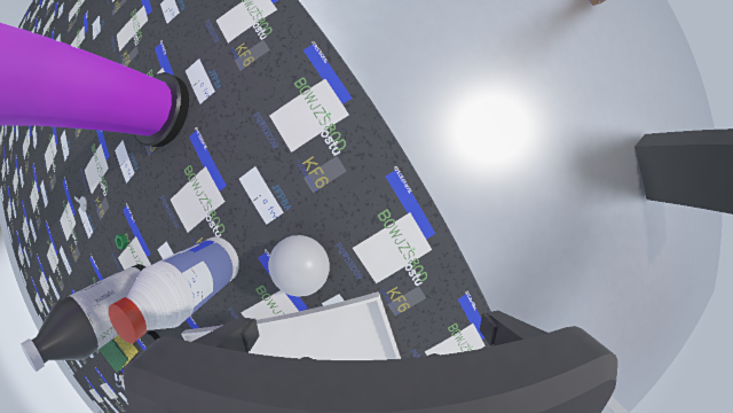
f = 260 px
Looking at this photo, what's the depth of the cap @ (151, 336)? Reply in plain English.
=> Measured from the camera, the cap @ (151, 336) is 26.2 cm away.
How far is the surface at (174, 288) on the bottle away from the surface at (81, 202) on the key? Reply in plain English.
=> Straight-line distance, the surface at (174, 288) on the bottle to the surface at (81, 202) on the key: 34 cm.
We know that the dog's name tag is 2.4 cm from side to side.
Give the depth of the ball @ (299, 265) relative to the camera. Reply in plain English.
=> The camera is separated from the ball @ (299, 265) by 20.7 cm.
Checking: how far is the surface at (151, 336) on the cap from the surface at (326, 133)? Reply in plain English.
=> In the real scene, the surface at (151, 336) on the cap and the surface at (326, 133) are separated by 38.3 cm, point to point.
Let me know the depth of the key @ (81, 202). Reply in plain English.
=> In camera coordinates, the key @ (81, 202) has a depth of 24.6 cm.
